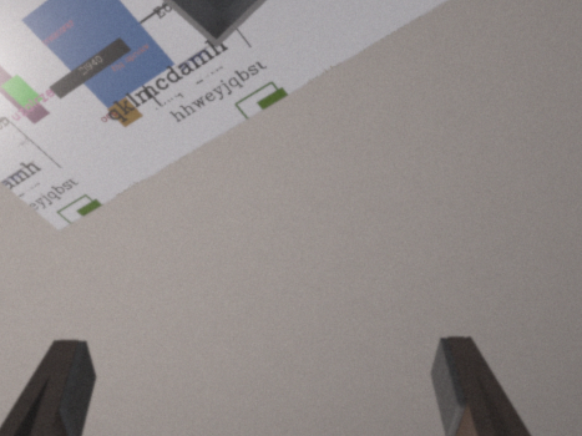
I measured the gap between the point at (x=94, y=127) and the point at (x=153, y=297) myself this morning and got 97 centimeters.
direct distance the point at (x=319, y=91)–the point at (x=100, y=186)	64 centimeters.
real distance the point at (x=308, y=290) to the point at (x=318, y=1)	101 centimeters.
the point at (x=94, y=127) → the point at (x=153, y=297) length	97 centimeters.
